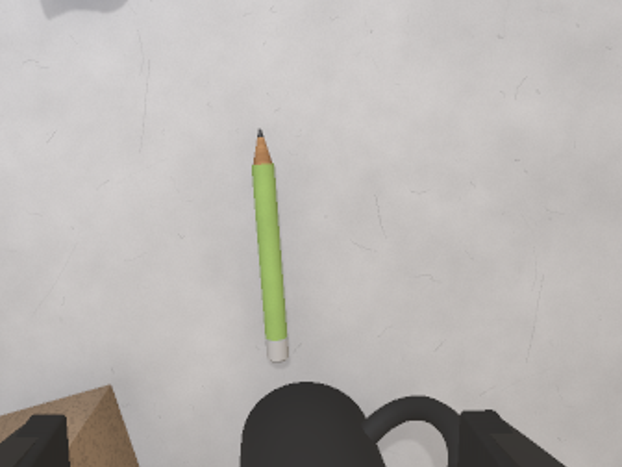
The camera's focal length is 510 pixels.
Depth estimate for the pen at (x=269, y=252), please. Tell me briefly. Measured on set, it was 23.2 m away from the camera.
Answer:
That 23.2 m doesn't fit this picture. I'd estimate 23.2 cm.
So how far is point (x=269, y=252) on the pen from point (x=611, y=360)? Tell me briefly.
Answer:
About 17.5 cm.
